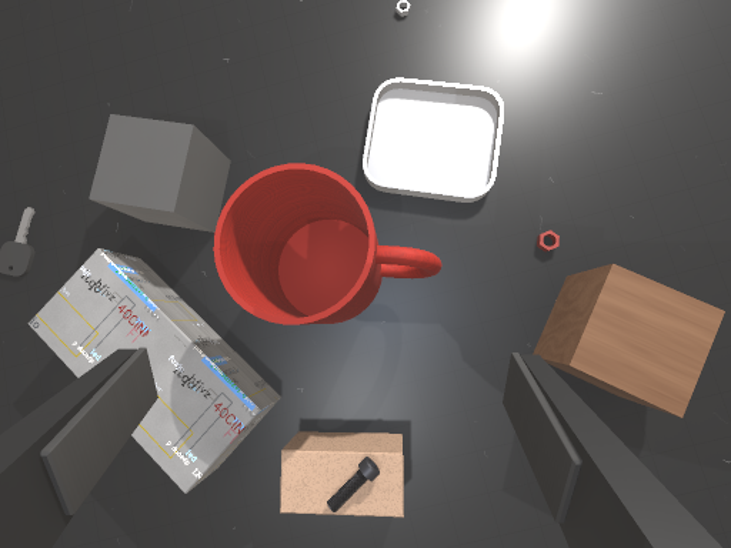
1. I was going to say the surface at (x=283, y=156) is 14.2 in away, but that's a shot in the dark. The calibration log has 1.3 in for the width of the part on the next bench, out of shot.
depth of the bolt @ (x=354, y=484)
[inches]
9.1 in
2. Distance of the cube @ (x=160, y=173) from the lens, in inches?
10.1 in
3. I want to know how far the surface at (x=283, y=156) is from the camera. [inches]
12.4 in
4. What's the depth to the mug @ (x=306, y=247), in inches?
11.8 in
